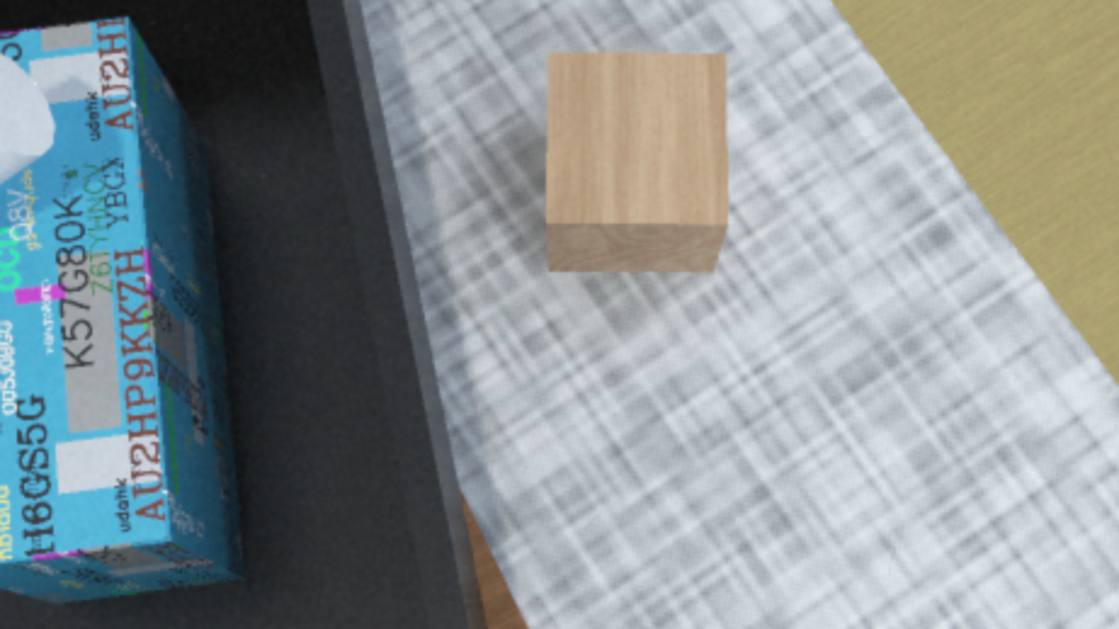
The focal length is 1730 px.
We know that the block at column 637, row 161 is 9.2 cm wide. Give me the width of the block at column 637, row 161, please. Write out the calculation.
True span ≈ 9.2 cm (given)
So the width is 9.2 cm.
